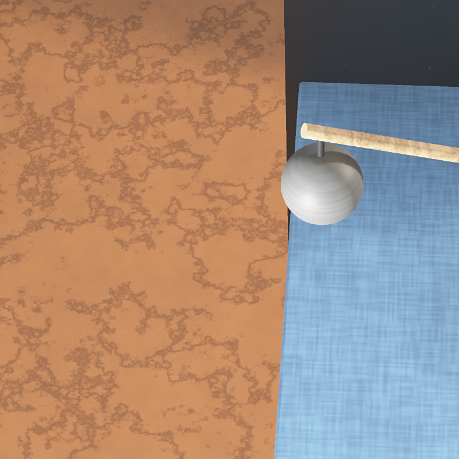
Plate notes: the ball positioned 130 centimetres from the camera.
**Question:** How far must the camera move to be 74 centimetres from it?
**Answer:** 56 centimetres

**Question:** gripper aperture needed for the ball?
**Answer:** 4.9 centimetres

